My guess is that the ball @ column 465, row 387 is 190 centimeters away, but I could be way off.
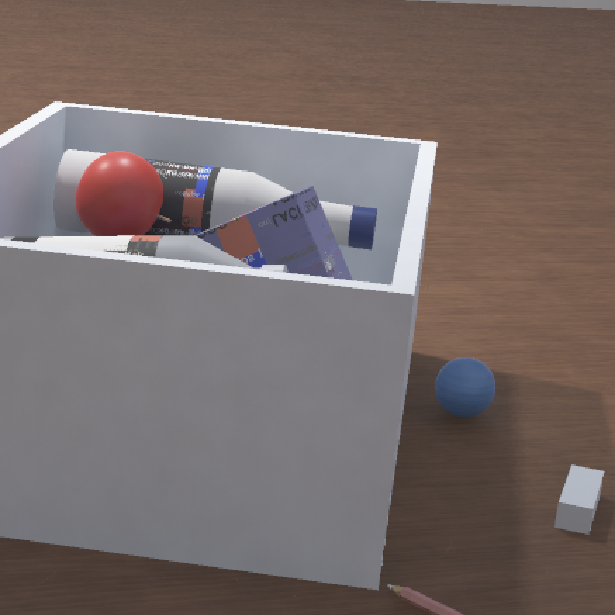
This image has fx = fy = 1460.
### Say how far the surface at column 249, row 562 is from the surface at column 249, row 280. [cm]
16.2 centimetres.

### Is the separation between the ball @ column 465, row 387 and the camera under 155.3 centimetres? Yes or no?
Yes.

